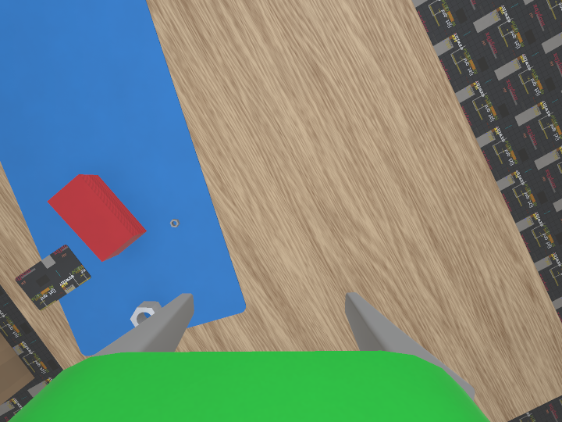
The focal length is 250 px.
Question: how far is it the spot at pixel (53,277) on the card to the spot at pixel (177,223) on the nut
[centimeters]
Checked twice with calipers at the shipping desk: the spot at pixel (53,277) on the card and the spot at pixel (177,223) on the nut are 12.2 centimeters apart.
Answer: Straight line: 12.2 centimeters.

